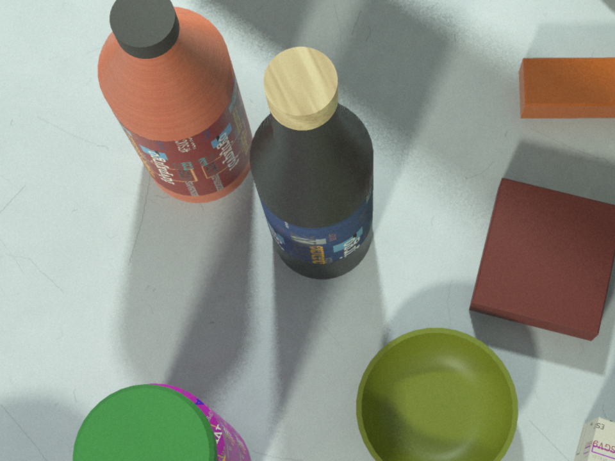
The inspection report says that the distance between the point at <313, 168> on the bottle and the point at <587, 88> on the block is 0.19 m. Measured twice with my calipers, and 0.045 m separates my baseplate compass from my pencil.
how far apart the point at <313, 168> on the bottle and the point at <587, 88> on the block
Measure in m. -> 0.19
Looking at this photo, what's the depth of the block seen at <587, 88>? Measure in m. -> 0.541
